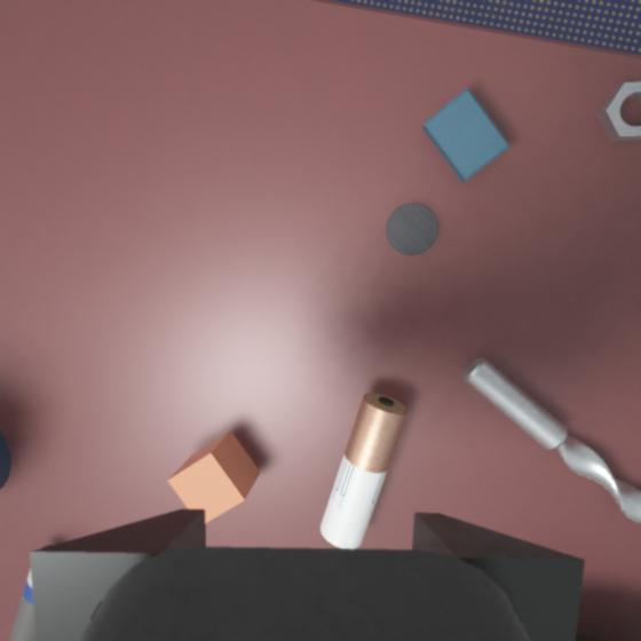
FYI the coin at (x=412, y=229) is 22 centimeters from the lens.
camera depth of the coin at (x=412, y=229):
22 centimeters
